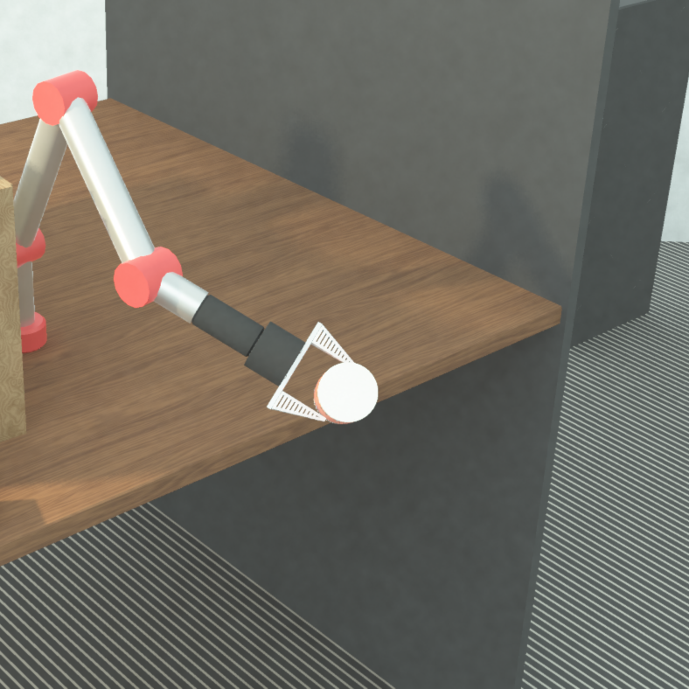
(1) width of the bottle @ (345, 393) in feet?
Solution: 0.2
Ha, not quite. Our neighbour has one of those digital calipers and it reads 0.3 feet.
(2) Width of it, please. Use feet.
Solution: 0.3
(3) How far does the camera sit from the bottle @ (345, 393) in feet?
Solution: 7.1
